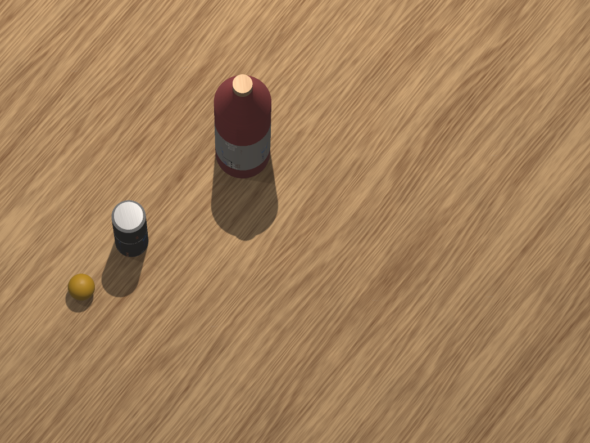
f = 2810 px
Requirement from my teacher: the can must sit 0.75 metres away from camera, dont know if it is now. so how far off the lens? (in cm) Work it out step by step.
Real size ≈ 5.1 cm
Opposite edges: (113, 231), (146, 226)
Apparent size = √((146 − 113)² + (231 − 226)²) = 33 px
Depth = focal length × real size ÷ apparent size = 2810 × 5.1 ÷ 33 = 434.3 cm
